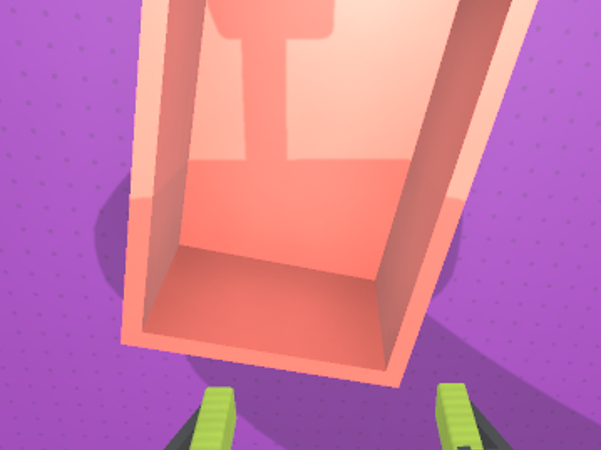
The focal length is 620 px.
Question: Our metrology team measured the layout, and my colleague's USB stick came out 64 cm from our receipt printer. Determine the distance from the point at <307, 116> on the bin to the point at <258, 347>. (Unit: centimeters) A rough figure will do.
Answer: 11 cm

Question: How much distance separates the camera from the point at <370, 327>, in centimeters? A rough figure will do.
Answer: 28 cm

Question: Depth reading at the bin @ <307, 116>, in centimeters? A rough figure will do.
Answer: 28 cm

